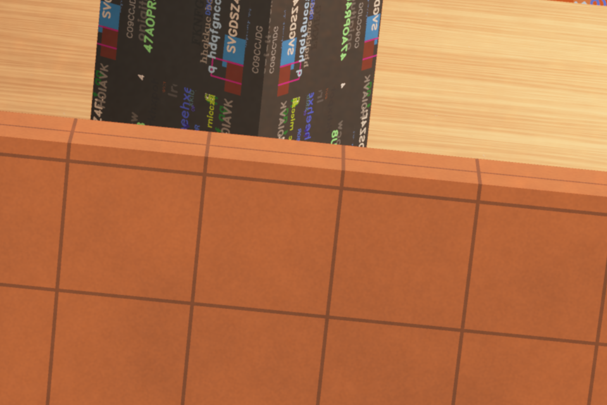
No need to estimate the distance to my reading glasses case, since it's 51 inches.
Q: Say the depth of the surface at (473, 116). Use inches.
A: 64.2 inches
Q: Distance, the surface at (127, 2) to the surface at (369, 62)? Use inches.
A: 3.6 inches
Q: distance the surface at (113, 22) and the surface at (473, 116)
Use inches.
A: 19.7 inches
